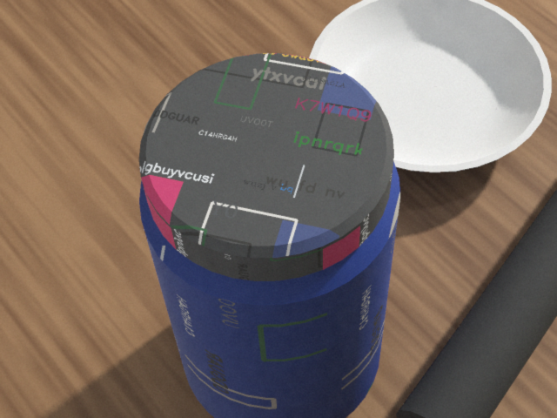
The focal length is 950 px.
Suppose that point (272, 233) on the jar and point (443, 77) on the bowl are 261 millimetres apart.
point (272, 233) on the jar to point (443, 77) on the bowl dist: 261 millimetres
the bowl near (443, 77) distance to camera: 517 millimetres
